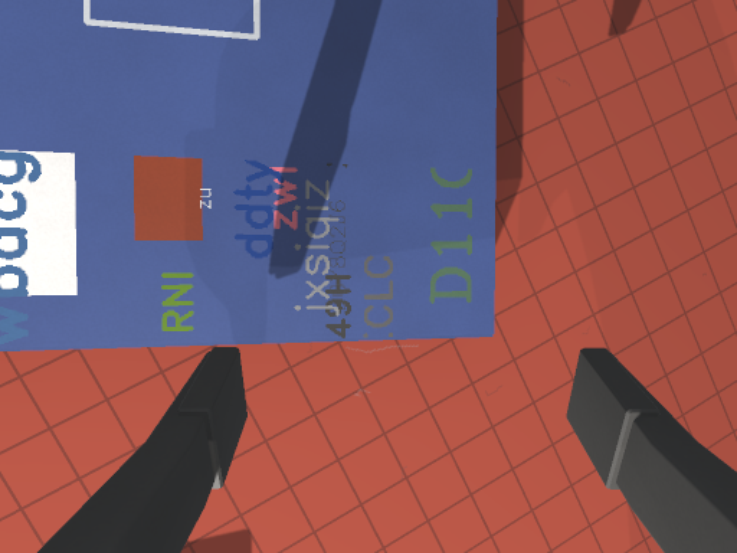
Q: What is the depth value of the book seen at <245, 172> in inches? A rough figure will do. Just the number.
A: 5
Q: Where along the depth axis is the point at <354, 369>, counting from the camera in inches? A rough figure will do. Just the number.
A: 7
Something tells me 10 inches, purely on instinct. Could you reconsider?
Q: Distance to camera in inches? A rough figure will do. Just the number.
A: 7
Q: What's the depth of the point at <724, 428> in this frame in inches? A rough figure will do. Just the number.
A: 8
